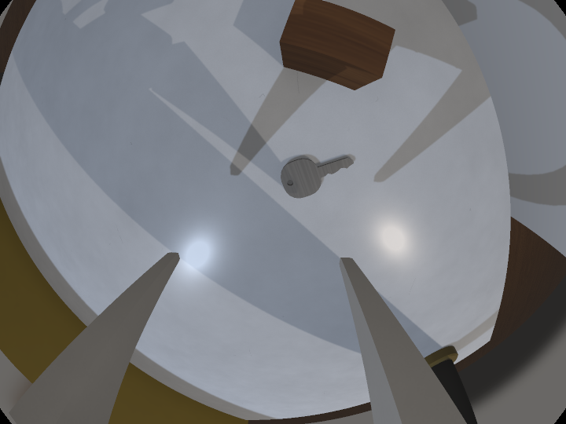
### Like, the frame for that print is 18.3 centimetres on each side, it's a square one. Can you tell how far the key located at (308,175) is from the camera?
That's 13.5 centimetres.

